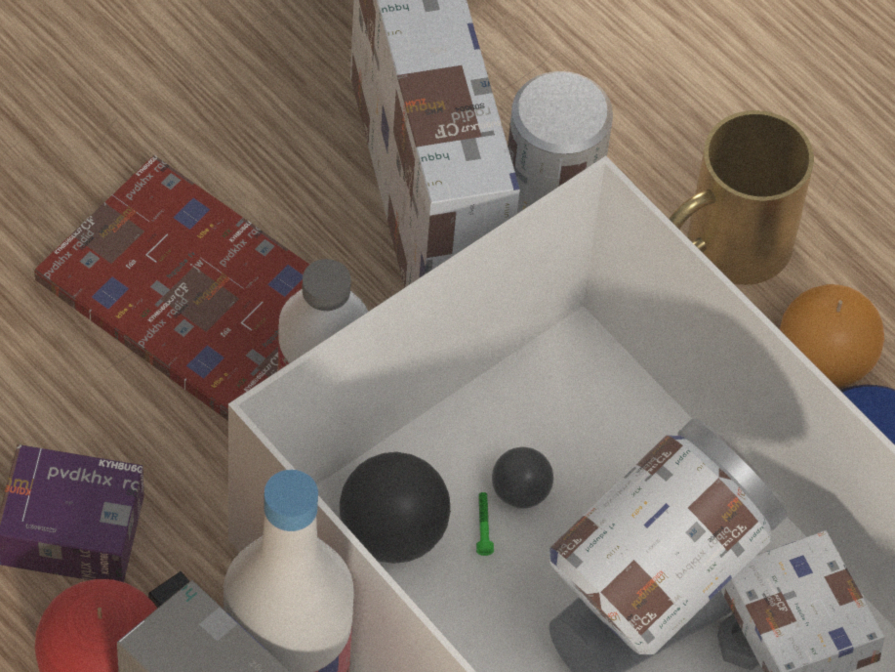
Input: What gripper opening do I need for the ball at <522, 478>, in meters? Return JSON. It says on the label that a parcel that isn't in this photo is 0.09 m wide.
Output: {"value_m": 0.04}
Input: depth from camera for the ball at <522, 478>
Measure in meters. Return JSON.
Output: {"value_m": 2.32}
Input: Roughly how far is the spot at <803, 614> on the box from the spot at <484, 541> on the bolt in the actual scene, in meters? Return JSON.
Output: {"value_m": 0.22}
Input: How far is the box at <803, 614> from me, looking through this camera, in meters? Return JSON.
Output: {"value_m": 2.21}
